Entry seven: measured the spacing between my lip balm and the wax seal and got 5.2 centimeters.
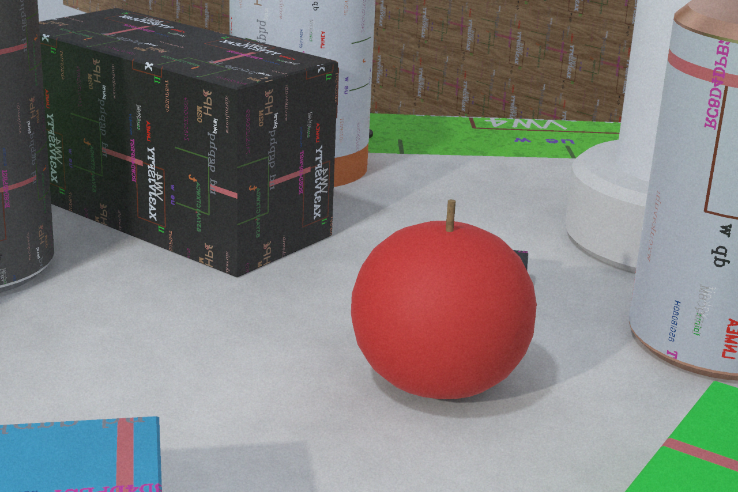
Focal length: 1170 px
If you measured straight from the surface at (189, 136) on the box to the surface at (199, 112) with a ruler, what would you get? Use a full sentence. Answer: In the real scene, the surface at (189, 136) on the box and the surface at (199, 112) are separated by 1.2 centimeters, point to point.
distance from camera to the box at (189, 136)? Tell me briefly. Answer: The depth at the box at (189, 136) is 45.6 centimeters.
